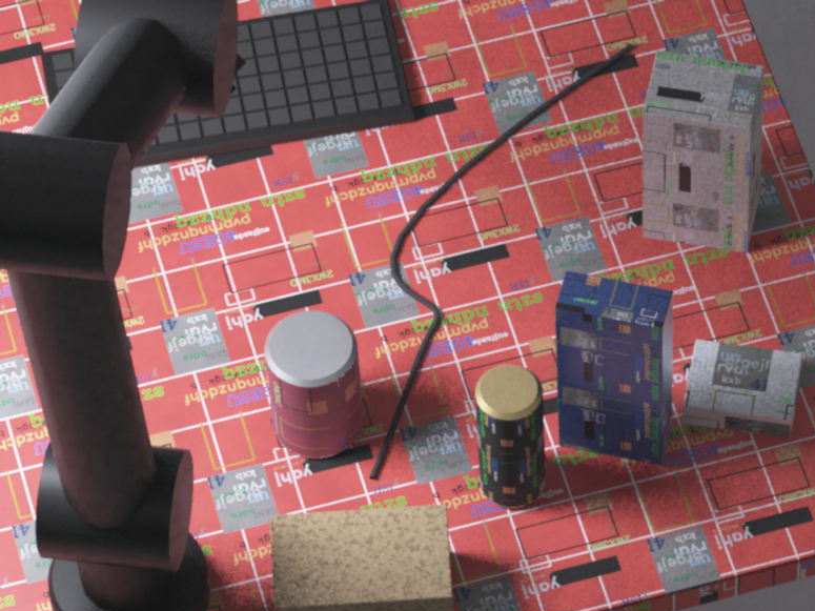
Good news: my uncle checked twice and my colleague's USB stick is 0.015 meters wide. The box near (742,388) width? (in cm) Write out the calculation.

Depth ≈ 396.3 cm
Edge pixels: (688, 381), (796, 396)
Span in the image = √((796 − 688)² + (396 − 381)²) = 109 px
Focal length ≈ 4900 px
Real span = depth × span in the image ÷ focal length = 396.3 × 109 ÷ 4900 = 8.8 cm
